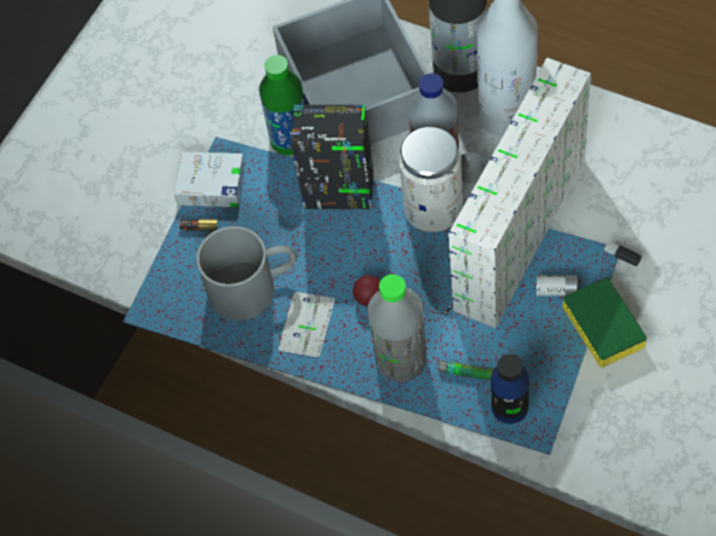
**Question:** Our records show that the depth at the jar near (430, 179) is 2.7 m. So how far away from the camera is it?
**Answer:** 2.7 m

